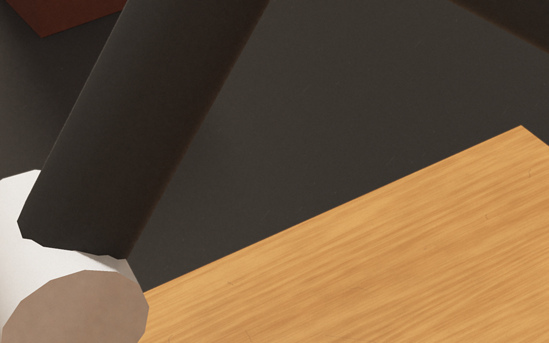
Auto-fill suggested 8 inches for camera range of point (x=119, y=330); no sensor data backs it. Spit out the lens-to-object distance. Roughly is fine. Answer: approximately 23 inches
